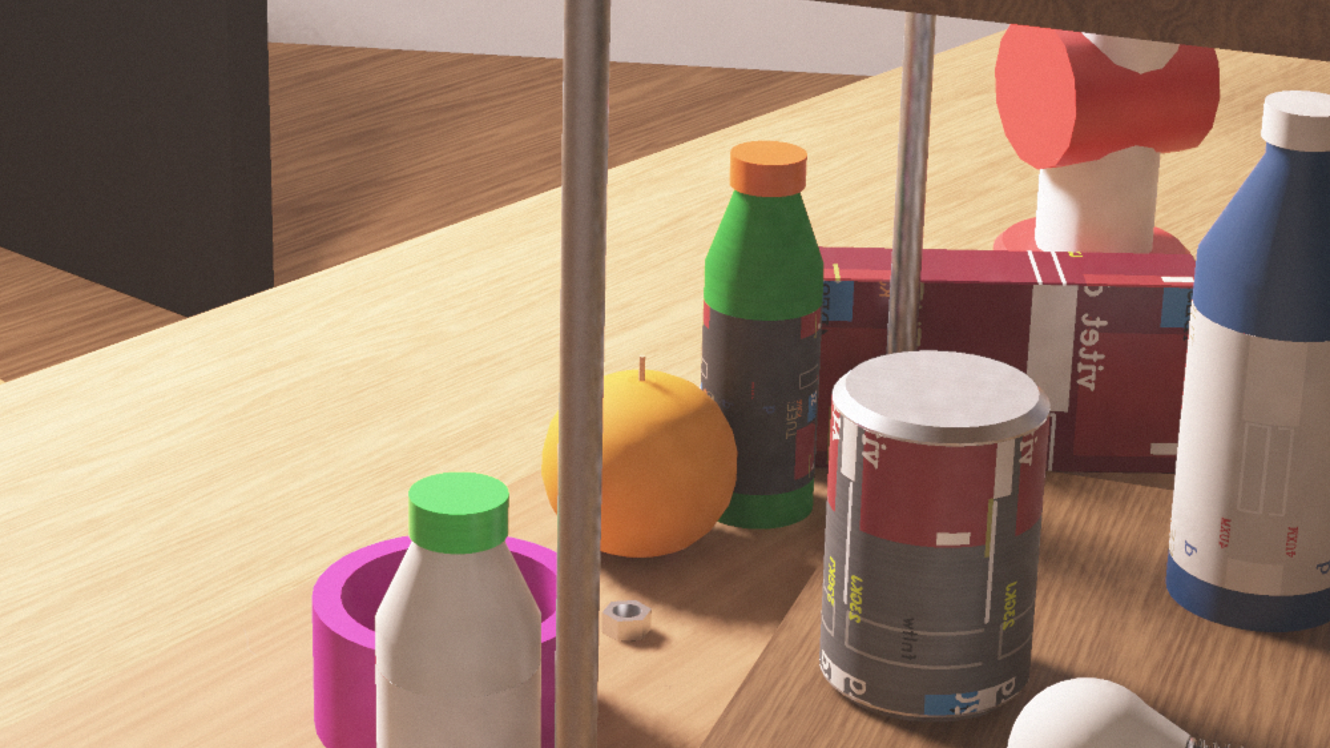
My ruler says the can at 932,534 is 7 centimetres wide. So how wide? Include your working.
Physical span ≈ 7.0 cm (from the question)
So the width is 7.0 cm.
